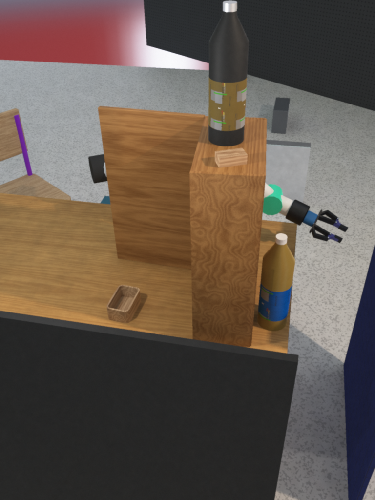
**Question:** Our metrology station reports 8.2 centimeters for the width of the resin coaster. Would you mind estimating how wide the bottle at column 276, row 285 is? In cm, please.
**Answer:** The true width of the bottle at column 276, row 285 is 8.4 centimeters.

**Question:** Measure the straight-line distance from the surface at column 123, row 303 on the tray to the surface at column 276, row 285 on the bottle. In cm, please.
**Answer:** The vector from the surface at column 123, row 303 on the tray to the surface at column 276, row 285 on the bottle has a length of 49.4 centimeters.

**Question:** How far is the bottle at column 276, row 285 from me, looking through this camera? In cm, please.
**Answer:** The z-distance from the camera to the bottle at column 276, row 285 is 137.3 centimeters.

